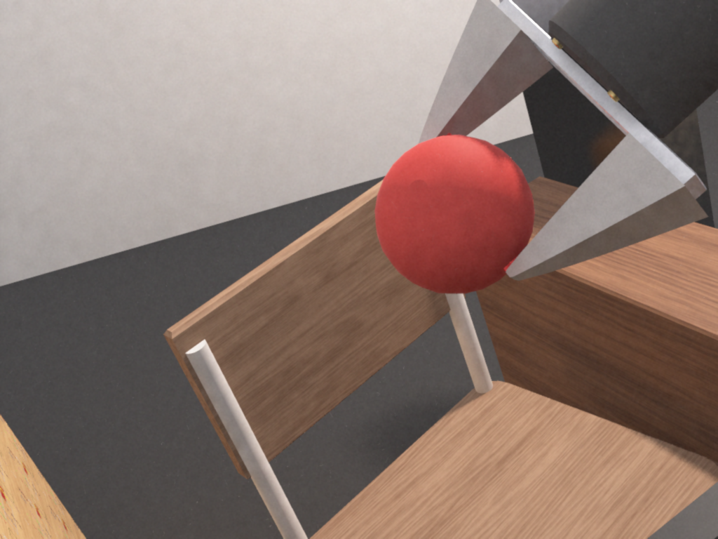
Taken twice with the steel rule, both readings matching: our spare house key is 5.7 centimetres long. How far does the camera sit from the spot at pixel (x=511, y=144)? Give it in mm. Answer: 3247 mm.
